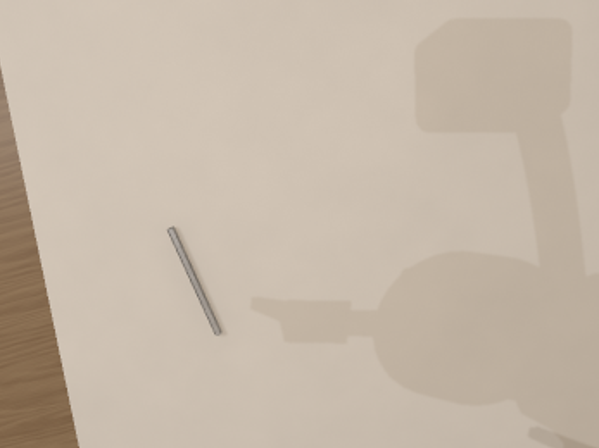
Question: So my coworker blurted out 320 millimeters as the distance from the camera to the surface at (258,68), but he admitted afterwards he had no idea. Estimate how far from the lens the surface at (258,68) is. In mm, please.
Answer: The distance between the lens and the surface at (258,68) is 280 millimeters.

